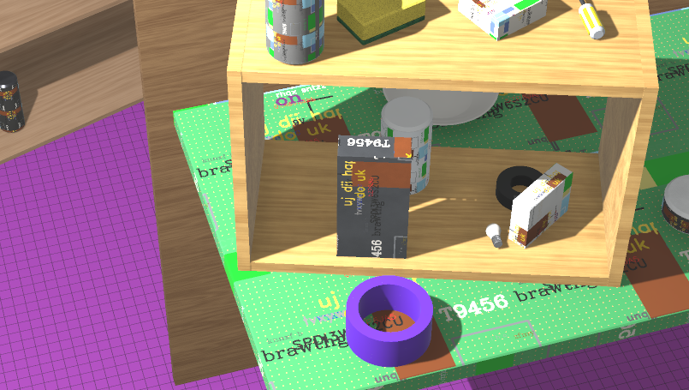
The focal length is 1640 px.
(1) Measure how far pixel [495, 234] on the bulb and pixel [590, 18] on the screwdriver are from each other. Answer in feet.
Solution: Approx. 1.1 ft.
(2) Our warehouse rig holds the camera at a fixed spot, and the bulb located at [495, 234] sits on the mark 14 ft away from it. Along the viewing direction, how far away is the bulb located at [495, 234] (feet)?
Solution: 14 ft.
